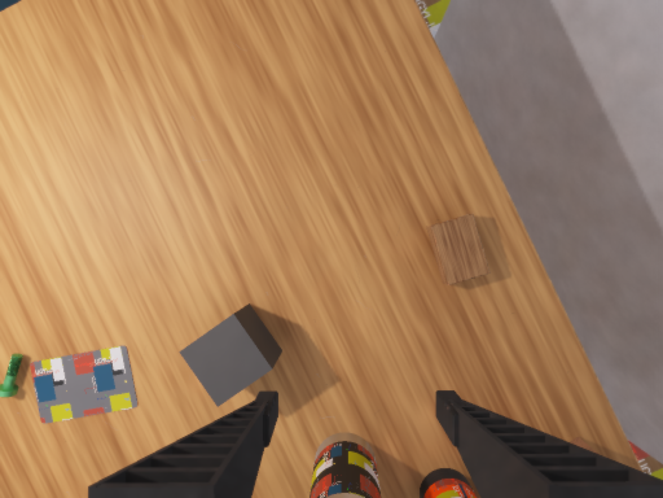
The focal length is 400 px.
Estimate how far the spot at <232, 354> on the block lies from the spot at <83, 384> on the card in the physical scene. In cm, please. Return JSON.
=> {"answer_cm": 15.5}
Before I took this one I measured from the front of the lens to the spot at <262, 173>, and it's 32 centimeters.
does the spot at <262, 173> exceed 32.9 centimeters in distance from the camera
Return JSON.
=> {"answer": false}
